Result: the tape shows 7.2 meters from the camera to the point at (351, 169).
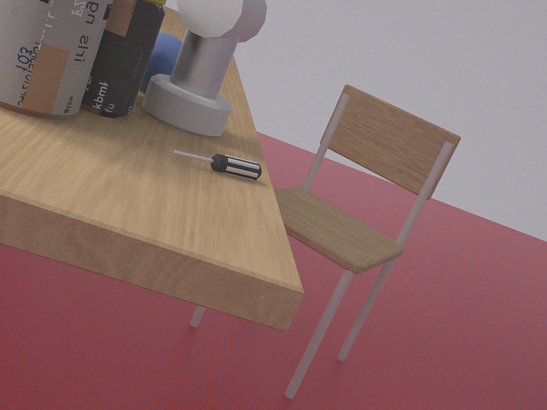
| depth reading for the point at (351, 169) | 7.2 meters |
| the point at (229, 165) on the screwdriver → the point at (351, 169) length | 6.614 meters |
